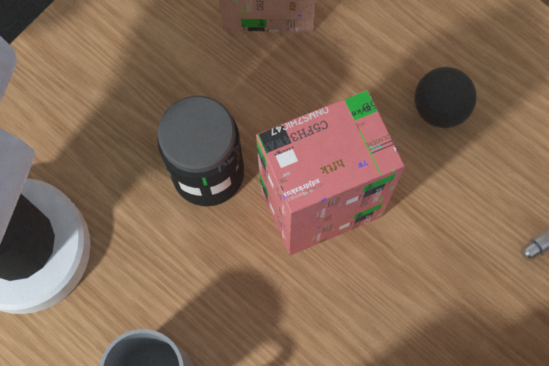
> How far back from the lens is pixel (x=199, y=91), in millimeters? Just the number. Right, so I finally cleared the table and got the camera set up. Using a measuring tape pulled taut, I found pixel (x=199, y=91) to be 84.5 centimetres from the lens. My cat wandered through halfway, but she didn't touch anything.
845
